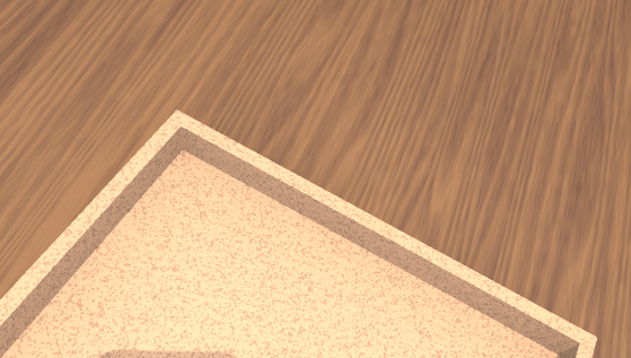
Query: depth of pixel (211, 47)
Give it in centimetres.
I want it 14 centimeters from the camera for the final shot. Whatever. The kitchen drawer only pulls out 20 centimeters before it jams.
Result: 24.7 centimeters
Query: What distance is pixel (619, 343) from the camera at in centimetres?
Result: 20.2 centimeters
